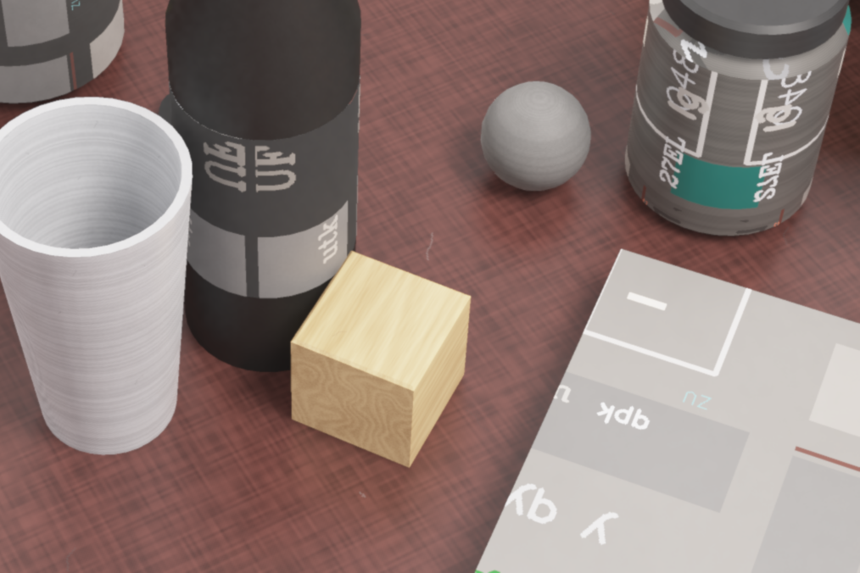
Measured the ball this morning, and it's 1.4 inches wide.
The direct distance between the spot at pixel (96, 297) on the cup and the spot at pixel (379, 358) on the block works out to 3.6 inches.
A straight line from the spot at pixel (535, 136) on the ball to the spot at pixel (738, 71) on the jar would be 3 inches long.
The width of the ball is 1.4 inches.
